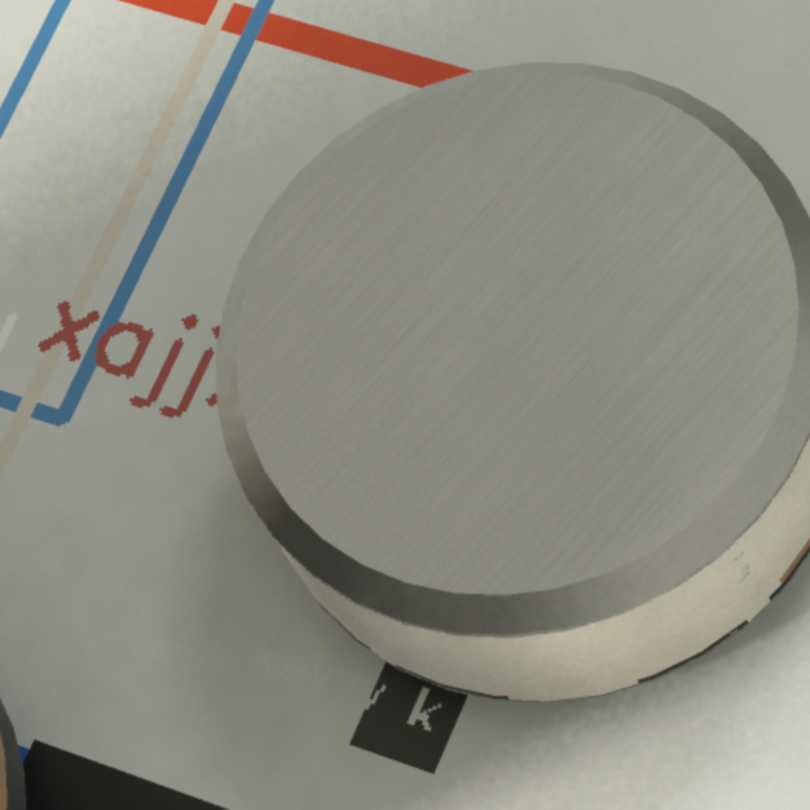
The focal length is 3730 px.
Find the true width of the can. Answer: about 8.4 cm
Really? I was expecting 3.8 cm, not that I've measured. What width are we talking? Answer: about 8.4 cm
